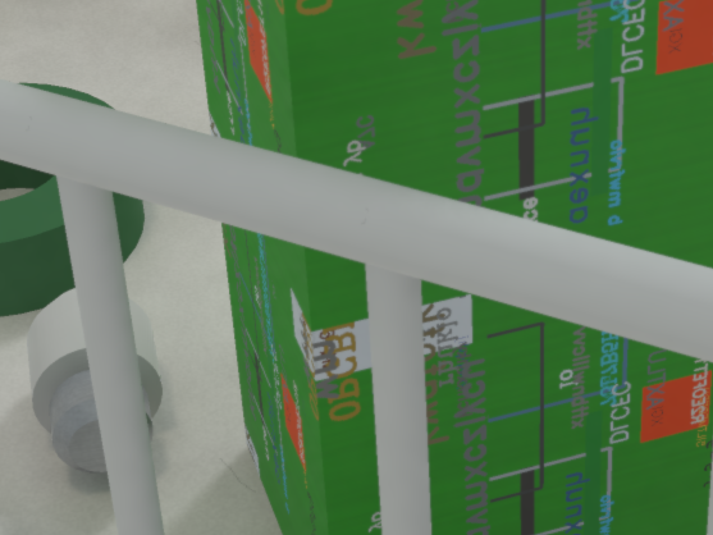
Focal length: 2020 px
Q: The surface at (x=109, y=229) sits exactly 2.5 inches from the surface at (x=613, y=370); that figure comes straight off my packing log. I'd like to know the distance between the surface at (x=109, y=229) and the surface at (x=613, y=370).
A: 2.5 inches
